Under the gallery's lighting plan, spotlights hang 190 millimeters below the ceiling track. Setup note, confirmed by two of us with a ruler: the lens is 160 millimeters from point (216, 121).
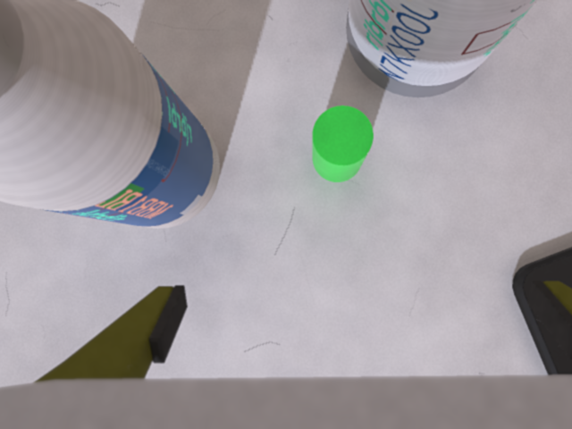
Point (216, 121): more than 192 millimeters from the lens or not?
Nope
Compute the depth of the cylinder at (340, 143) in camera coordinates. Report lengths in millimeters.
127 millimeters
